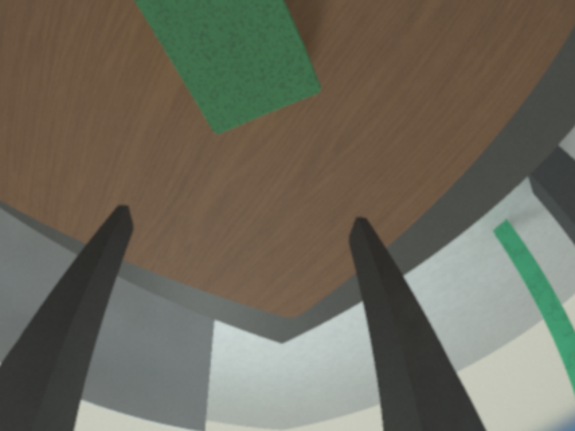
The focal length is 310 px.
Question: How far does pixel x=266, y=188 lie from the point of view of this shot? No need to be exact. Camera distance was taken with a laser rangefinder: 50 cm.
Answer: That's 50 cm.

